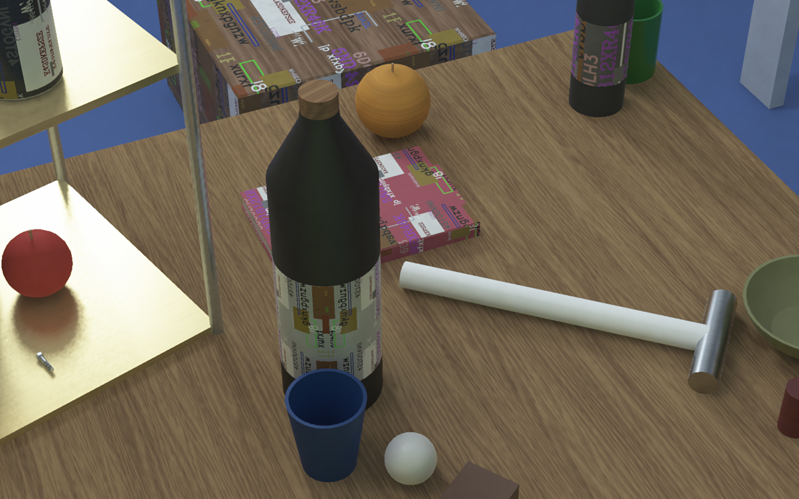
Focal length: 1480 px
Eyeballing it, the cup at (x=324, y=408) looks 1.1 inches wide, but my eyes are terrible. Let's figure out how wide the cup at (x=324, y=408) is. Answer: I'd say 2.3 inches.
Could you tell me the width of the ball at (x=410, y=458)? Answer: Maybe 1.6 inches.
